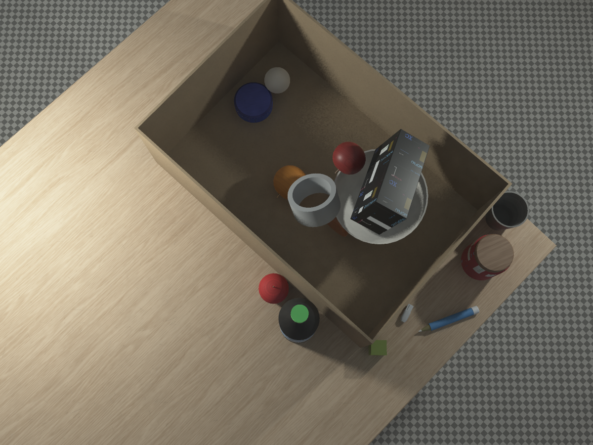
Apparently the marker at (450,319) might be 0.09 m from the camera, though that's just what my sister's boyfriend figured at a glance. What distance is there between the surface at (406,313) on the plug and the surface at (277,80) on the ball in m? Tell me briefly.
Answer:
I'd say 0.57 m.
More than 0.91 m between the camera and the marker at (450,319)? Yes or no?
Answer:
Yes.
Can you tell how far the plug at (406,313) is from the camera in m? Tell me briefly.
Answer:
Roughly 1.44 m.
